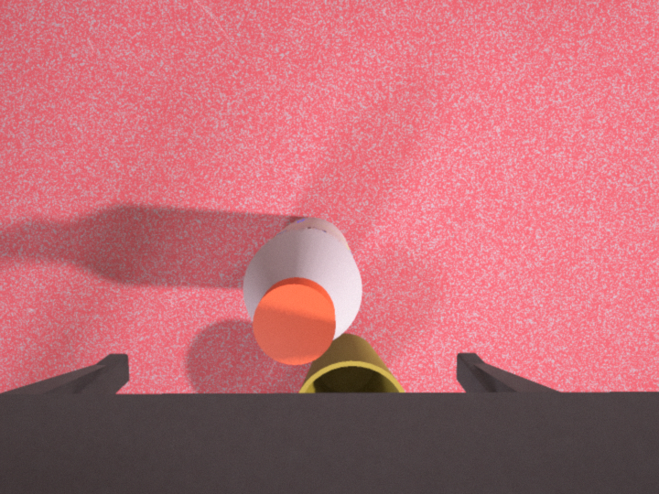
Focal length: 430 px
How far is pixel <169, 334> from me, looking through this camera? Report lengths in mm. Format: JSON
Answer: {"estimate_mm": 342}
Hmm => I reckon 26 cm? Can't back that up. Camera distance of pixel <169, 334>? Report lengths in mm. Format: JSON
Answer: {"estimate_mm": 342}
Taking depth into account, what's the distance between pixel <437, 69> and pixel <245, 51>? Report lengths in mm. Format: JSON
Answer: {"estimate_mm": 142}
